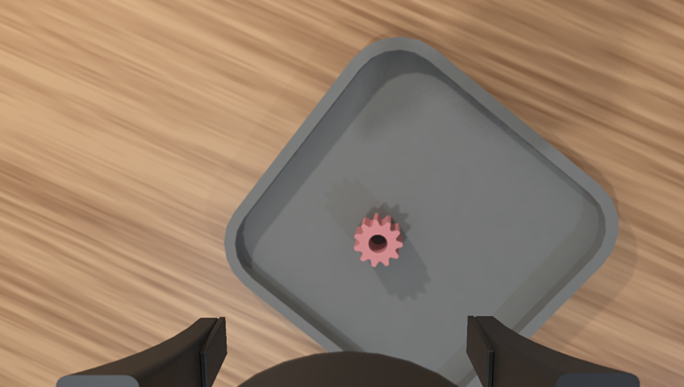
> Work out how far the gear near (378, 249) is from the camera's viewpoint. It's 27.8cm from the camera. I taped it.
27.8cm, going by the figure you gave.
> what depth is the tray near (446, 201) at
It's 27.9cm away.
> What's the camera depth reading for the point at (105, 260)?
31.1cm.
